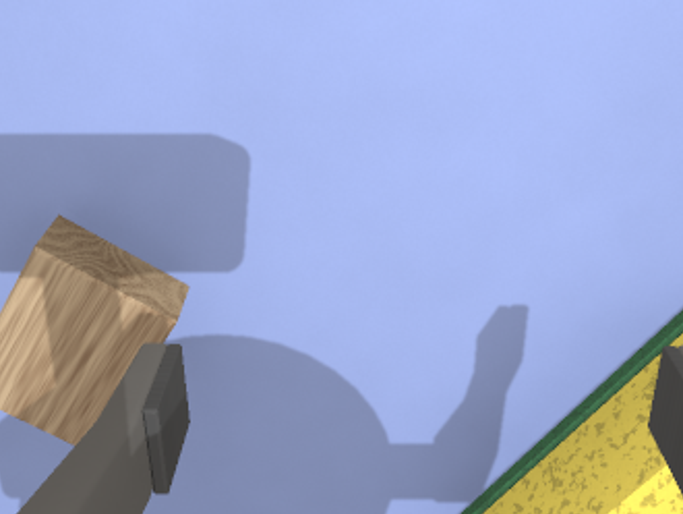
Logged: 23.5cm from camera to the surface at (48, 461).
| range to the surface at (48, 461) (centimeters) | 23.5 |
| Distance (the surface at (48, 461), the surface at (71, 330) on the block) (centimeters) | 6.3 |
